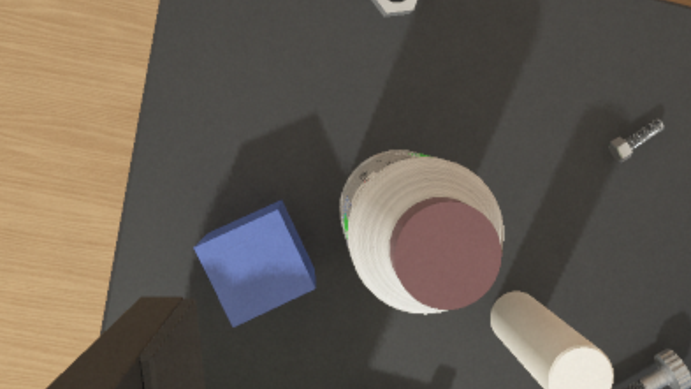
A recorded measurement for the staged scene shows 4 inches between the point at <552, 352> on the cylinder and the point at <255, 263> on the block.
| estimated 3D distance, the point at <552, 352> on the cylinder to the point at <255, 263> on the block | 4 inches |
